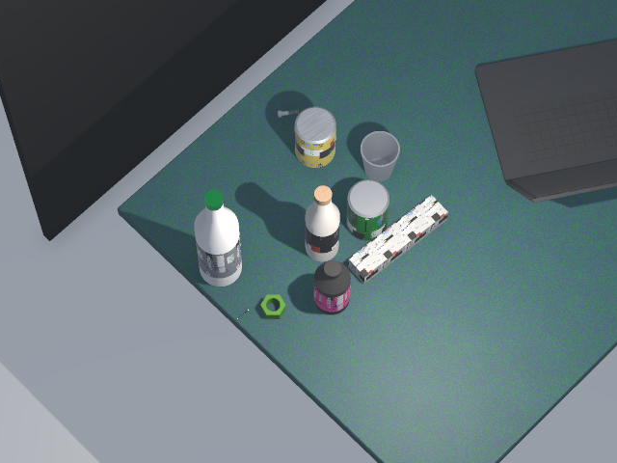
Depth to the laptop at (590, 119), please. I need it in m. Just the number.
3.64
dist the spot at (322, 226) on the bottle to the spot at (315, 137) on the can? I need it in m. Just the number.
0.19
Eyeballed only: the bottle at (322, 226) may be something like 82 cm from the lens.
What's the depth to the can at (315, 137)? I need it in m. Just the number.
3.52
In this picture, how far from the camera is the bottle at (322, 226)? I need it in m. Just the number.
3.41
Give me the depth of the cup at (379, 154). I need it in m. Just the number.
3.61
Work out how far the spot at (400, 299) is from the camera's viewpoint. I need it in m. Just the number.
3.52
